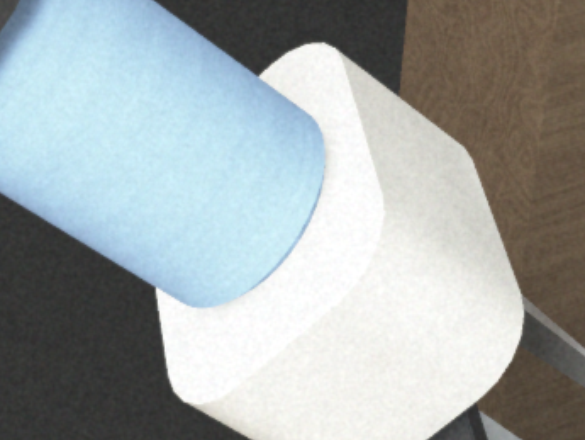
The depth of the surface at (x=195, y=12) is 120.7 inches.
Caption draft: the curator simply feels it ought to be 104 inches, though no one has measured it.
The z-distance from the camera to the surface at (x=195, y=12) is 120.7 inches.
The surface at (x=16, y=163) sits 12.8 inches from the camera.
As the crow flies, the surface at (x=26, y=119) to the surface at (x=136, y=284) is 80.2 inches.
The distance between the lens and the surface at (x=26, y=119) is 12.5 inches.
